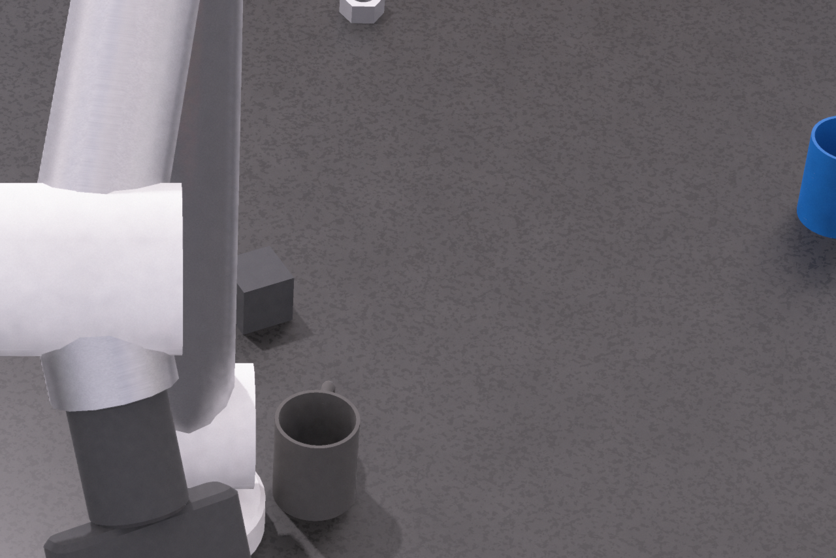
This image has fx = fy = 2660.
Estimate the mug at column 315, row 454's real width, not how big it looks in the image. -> About 0.06 m.
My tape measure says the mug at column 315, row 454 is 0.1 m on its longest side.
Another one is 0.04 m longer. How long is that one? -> That comes to 0.14 m.
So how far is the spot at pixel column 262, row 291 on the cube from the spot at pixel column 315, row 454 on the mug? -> Straight line: 0.23 m.
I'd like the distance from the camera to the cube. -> That's 2.19 m.
